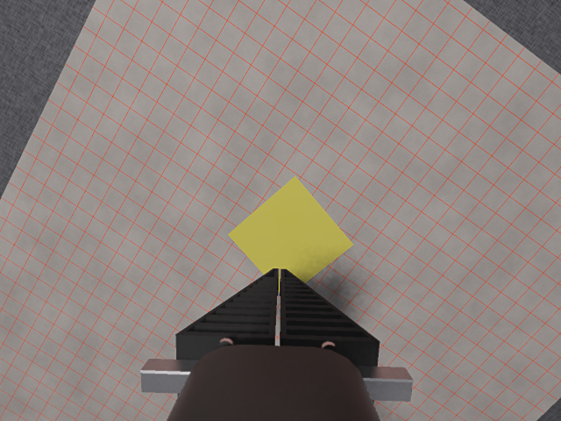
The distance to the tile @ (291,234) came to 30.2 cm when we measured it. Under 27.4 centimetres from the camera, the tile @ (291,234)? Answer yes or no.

no

